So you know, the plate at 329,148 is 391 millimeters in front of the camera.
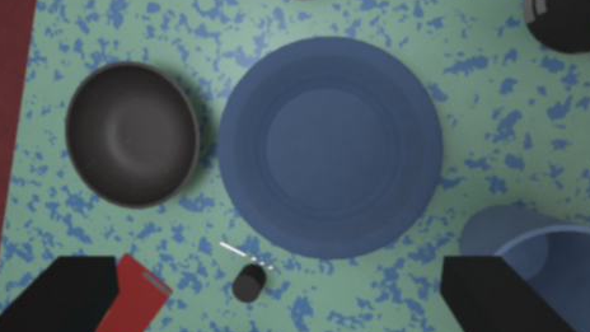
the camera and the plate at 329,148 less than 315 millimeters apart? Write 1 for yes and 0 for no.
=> 0
